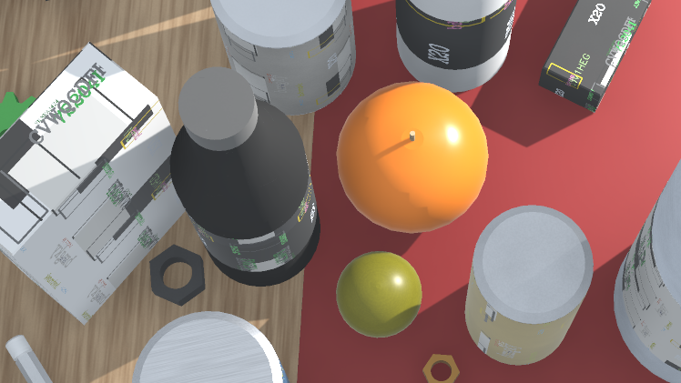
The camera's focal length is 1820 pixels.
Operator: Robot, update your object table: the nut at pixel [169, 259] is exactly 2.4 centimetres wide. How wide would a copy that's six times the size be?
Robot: 14.4 centimetres
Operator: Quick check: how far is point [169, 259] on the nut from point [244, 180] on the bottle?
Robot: About 14.1 centimetres
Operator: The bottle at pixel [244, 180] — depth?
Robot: About 63.9 centimetres
